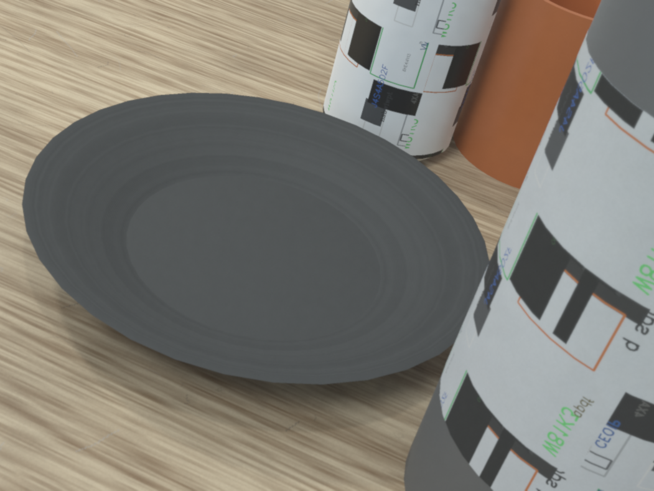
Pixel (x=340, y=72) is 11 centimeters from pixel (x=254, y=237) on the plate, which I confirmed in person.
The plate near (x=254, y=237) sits 37.5 centimeters from the camera.
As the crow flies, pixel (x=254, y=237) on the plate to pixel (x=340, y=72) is 11 centimeters.
